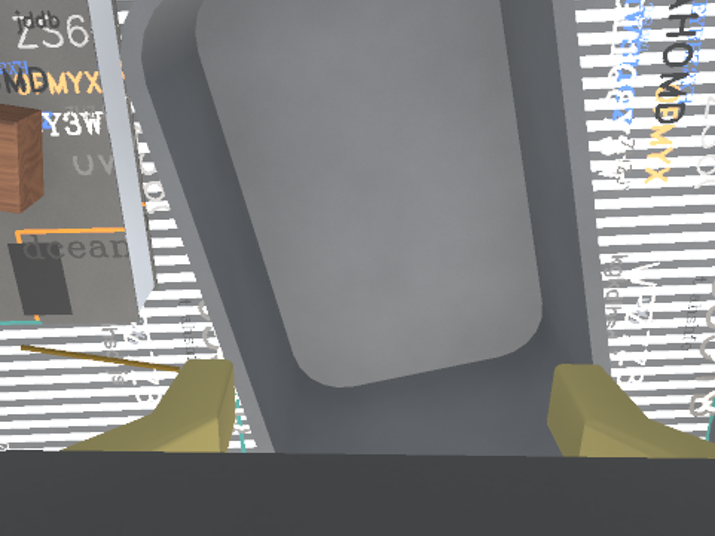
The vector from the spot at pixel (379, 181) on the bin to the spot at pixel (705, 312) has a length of 166 mm.
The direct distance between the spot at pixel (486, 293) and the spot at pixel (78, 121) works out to 187 mm.
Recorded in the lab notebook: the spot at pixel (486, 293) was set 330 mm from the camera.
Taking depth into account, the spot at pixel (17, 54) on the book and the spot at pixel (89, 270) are 86 mm apart.
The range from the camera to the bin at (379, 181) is 309 mm.
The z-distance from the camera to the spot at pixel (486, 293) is 330 mm.
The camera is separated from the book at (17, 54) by 257 mm.
